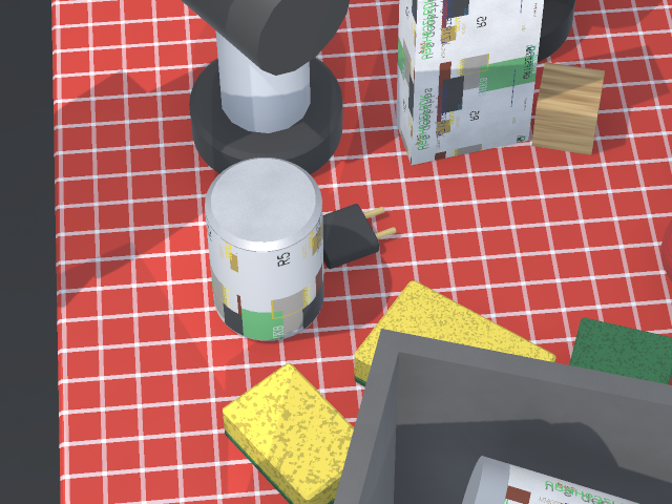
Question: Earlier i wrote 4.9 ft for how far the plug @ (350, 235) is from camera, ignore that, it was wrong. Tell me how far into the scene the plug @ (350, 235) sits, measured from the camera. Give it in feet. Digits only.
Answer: 4.6

